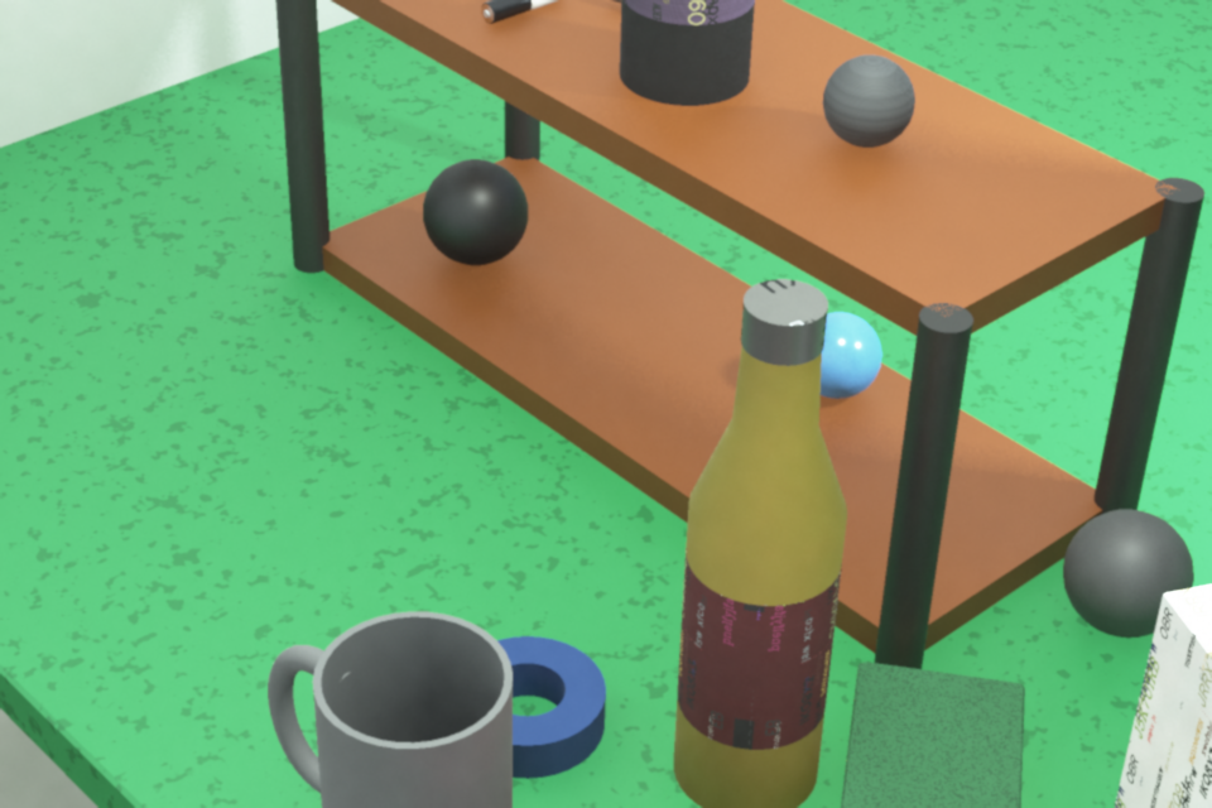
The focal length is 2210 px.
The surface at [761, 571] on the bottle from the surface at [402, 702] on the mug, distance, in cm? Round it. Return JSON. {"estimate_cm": 15}
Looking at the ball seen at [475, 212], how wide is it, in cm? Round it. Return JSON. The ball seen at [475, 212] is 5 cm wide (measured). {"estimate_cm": 5}
